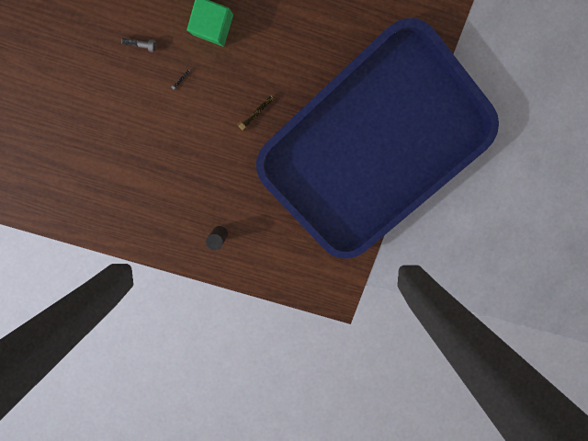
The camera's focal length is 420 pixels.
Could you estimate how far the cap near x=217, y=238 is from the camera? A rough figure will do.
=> Roughly 0.42 m.
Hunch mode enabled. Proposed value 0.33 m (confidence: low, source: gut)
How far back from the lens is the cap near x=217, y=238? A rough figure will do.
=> Roughly 0.42 m.
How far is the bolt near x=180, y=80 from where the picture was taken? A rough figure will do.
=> Roughly 0.41 m.
